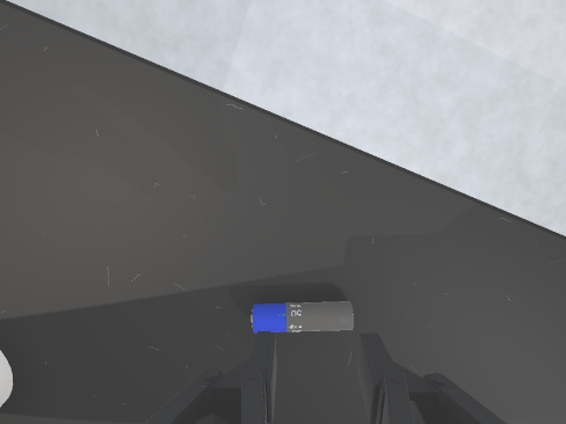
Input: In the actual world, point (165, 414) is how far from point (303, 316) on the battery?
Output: About 11 cm
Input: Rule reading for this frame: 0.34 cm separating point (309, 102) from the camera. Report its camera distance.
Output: That 0.34 cm doesn't fit this picture. I'd estimate 88 cm.
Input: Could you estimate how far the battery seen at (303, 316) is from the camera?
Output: About 20 cm
